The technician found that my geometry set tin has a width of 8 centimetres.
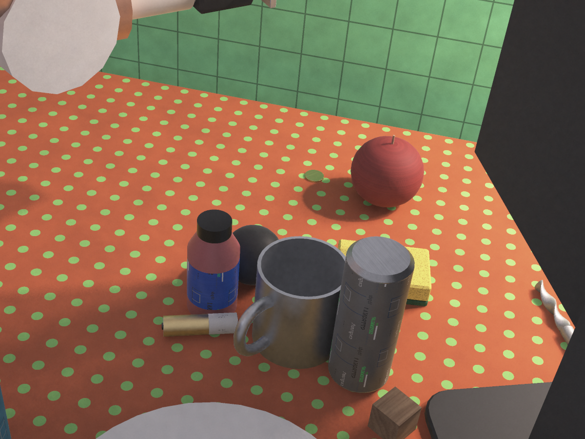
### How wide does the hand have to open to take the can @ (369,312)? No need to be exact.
5 centimetres.

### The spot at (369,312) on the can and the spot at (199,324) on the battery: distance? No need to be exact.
17 centimetres.

